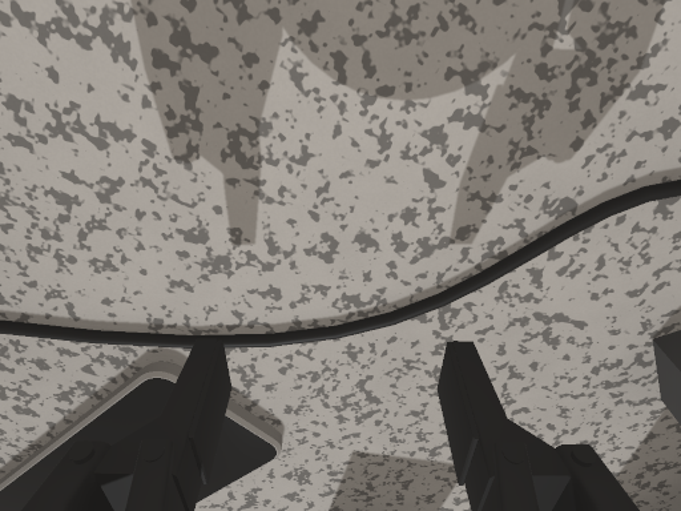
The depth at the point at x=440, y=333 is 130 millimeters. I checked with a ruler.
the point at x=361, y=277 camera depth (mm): 119
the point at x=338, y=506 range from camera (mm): 180
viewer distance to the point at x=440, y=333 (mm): 130
